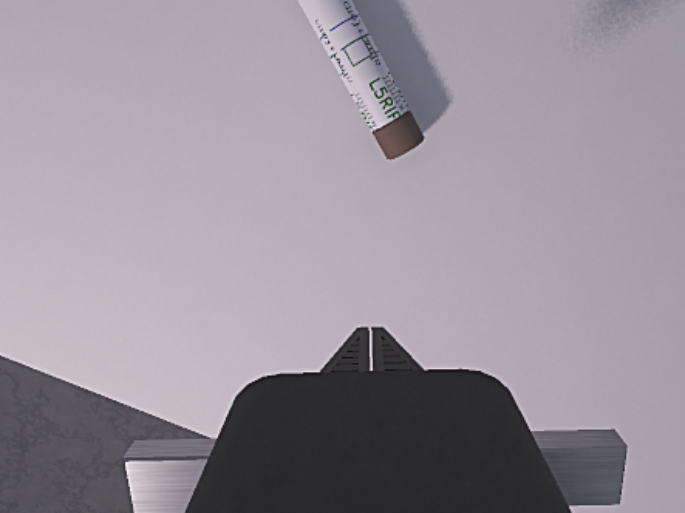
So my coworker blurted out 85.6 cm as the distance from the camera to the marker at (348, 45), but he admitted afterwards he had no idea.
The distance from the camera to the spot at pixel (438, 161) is 22.7 cm.
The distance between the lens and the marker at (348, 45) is 19.6 cm.
